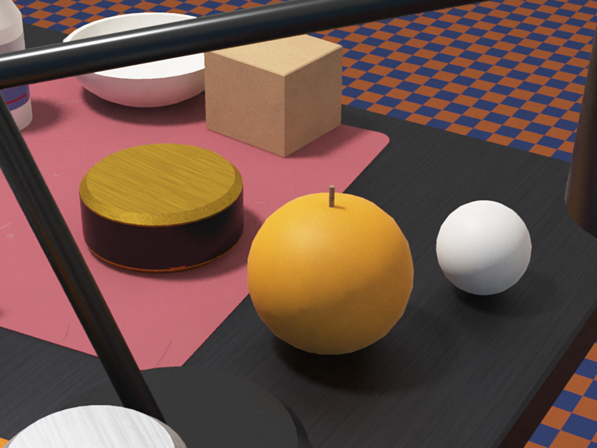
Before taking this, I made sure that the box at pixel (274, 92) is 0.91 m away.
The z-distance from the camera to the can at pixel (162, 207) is 0.78 m.
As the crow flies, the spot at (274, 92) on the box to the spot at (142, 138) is 0.11 m.
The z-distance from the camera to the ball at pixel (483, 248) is 0.75 m.
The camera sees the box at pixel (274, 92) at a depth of 0.91 m.
